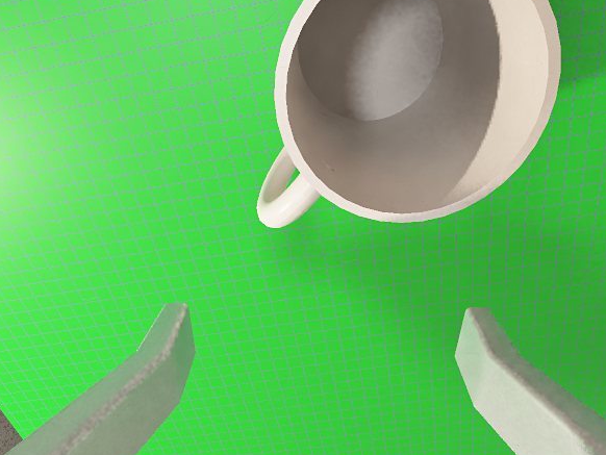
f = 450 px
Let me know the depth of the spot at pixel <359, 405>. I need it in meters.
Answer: Roughly 0.328 m
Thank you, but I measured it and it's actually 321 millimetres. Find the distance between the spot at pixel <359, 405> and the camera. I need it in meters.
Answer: 0.321 m
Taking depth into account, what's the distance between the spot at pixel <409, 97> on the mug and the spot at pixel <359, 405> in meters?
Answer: Roughly 0.219 m
